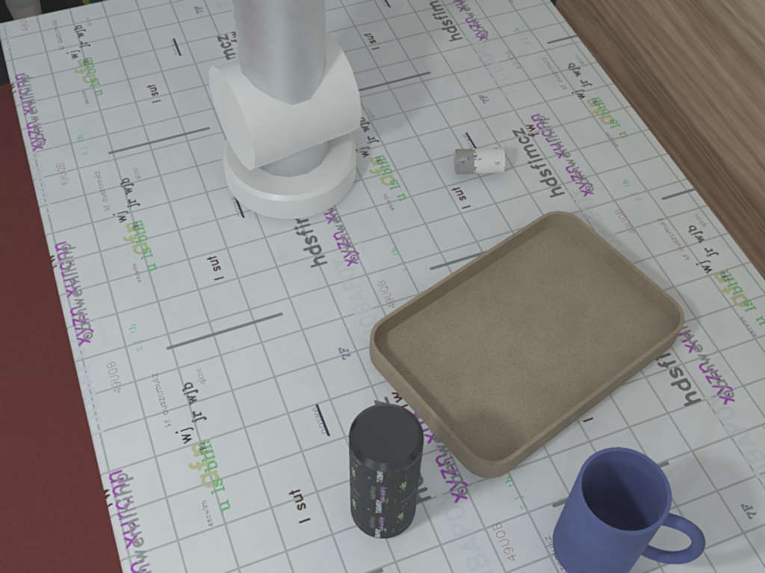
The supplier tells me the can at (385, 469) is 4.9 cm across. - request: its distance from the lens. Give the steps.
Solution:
Real size = 4.9 cm, as given
Edges: (350, 471), (420, 471)
Size in pixels = 420 - 350 = 70 px
Focal length ~ 940 px
Distance = focal length * real size / size in pixels = 940 * 4.9 / 70 = 65.8 cm
